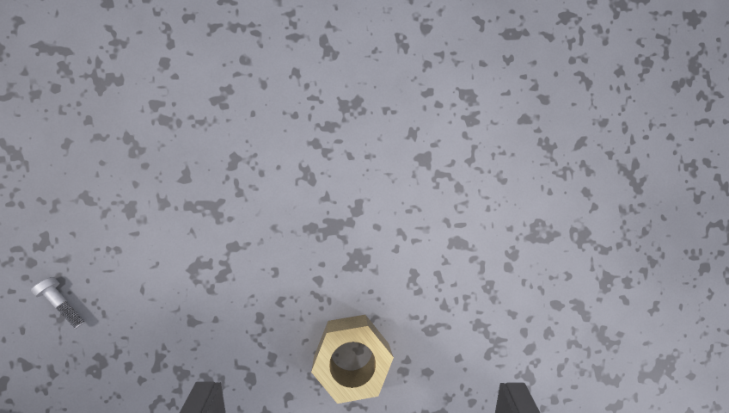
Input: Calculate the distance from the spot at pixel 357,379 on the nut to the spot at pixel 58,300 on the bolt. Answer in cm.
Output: 14 centimeters.
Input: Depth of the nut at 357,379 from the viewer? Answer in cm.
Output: 17 centimeters.
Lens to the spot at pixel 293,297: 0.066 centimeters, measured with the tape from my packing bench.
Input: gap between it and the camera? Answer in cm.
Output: It looks closer to 18 centimeters, so I'd double-check that 0.066 centimeters.
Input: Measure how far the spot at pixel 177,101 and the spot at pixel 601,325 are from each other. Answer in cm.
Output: 24 centimeters.
